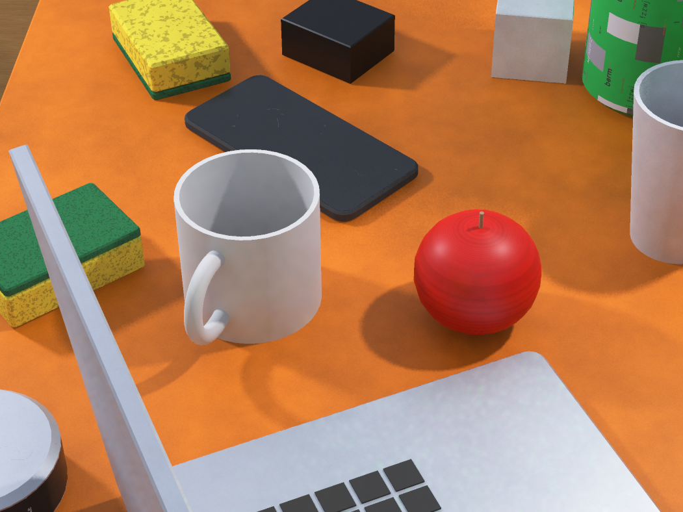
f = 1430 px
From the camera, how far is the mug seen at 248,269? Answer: 78.4 cm
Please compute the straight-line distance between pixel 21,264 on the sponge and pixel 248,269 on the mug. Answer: 14 cm
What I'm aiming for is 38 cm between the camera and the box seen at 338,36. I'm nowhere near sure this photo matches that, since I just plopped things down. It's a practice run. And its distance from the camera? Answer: 100.7 cm
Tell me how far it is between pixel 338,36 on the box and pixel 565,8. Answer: 15.9 cm
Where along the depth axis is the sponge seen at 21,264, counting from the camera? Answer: 82.8 cm
